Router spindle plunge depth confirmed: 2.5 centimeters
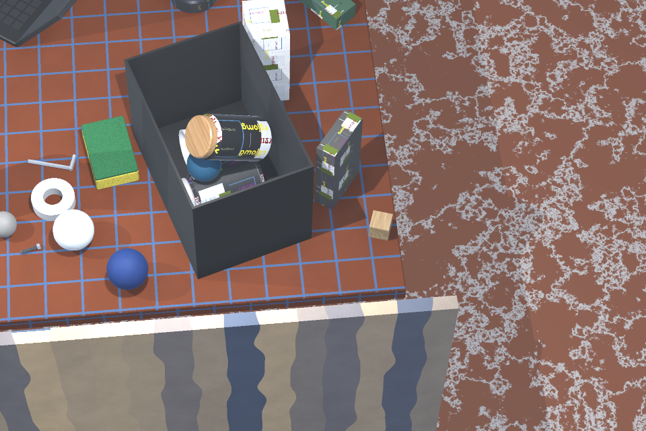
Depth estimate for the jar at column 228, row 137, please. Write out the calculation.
Real size: about 14.0 cm
Edge pixels: (185, 136), (271, 138)
Size in the image = sqrt((271 - 185)^2 + (138 - 136)^2) = 86 px
Focal length: about 1790 px
Distance = focal length * real size / size in the image = 1790 * 14.0 / 86 = 291.4 cm
